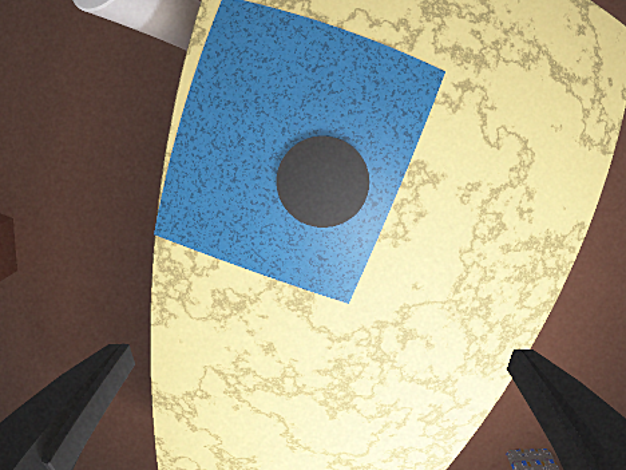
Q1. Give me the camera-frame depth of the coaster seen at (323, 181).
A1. Close to 35 cm.

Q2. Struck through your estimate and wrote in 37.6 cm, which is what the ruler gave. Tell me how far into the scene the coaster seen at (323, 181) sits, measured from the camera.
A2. That's 37.6 cm.

